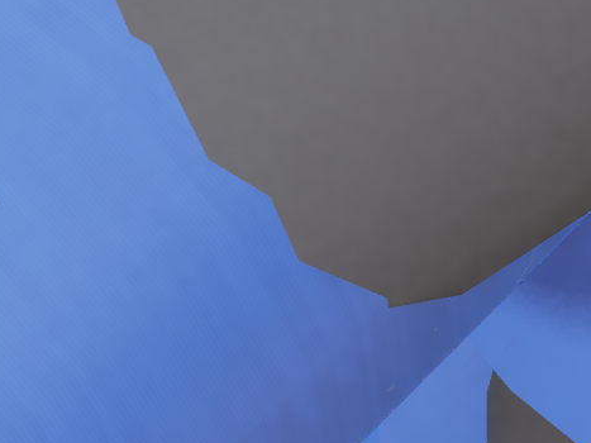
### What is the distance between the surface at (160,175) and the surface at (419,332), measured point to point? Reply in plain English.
Around 0.051 metres, point to point.

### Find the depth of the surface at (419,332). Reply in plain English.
Roughly 0.357 metres.

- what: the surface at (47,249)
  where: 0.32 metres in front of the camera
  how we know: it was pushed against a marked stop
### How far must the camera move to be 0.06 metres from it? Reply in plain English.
That would be 0.26 metres.

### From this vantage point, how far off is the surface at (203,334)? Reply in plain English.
It's 0.329 metres away.

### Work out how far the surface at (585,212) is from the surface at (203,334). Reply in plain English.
0.059 metres

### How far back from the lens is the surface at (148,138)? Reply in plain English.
It's 0.328 metres away.

